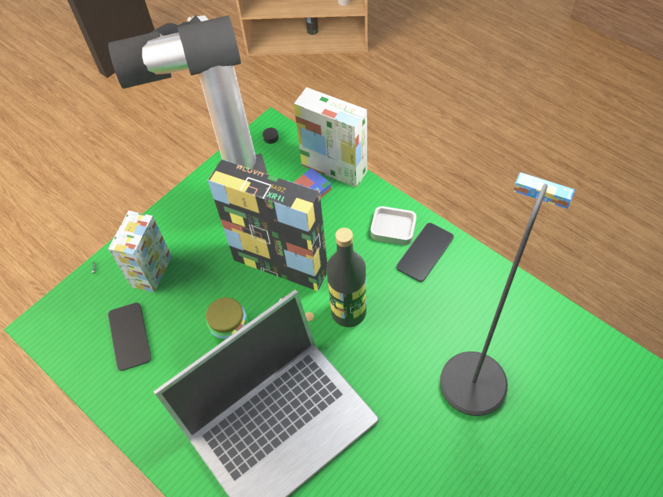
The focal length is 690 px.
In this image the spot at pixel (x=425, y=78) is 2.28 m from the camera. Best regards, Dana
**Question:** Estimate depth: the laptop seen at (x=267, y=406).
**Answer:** 1.04 m.

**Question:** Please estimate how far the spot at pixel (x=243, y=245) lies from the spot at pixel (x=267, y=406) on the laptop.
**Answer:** I get 0.26 m.

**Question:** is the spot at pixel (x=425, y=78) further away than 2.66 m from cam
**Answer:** nope

